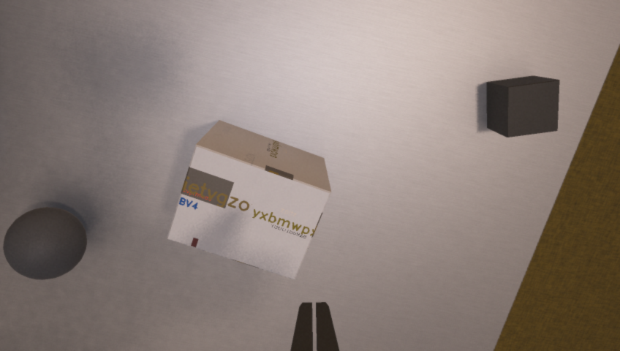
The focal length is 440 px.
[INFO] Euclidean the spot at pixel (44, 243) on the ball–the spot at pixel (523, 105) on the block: 0.317 m
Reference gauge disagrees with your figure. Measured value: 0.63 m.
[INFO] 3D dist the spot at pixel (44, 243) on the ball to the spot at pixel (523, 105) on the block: 0.63 m
